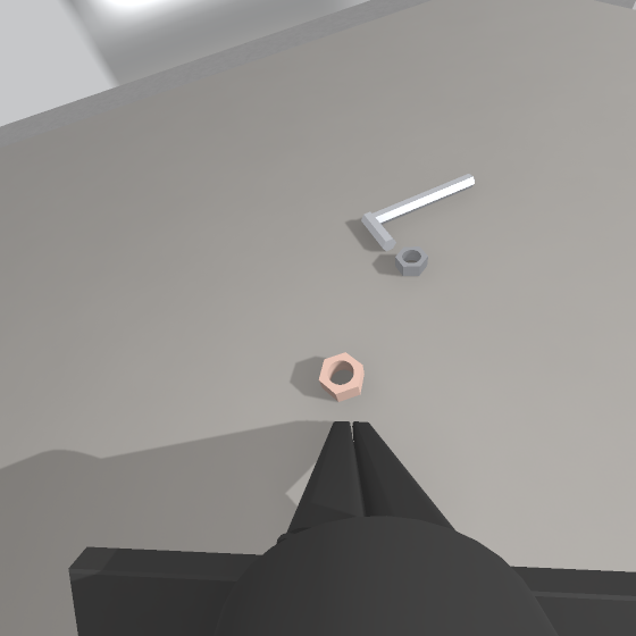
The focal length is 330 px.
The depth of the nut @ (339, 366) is 166mm.
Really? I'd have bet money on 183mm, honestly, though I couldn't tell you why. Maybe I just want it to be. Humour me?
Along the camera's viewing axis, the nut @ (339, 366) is 166mm out.
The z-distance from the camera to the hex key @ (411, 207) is 223mm.
